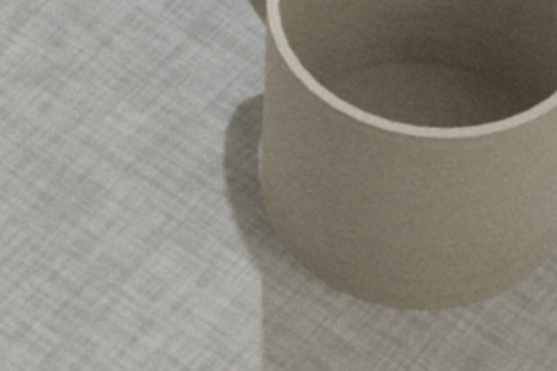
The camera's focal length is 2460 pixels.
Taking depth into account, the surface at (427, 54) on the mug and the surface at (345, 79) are 0.026 m apart.
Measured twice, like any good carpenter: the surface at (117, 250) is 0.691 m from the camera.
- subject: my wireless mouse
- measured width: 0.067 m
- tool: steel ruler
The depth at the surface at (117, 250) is 0.691 m.
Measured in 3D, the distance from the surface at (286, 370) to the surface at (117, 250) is 0.062 m.
